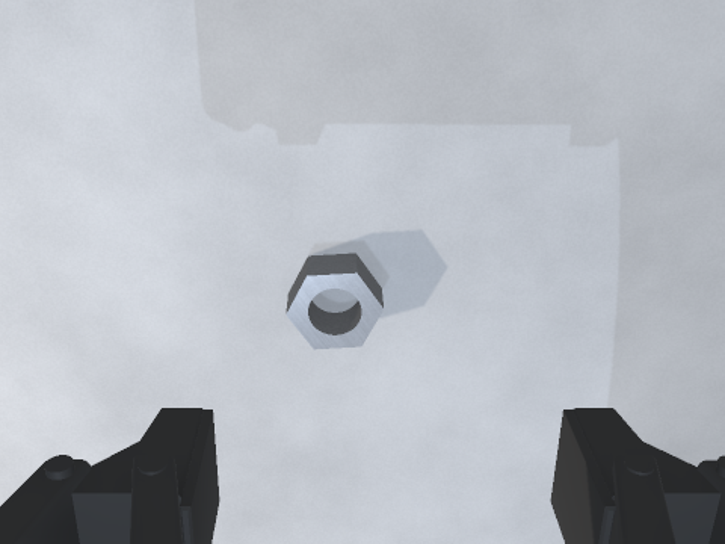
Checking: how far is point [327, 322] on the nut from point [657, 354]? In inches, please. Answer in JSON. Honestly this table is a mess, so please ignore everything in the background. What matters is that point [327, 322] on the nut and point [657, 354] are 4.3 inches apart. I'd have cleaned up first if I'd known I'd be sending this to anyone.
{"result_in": 4.3}

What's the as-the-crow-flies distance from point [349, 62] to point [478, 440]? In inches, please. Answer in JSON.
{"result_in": 5.4}

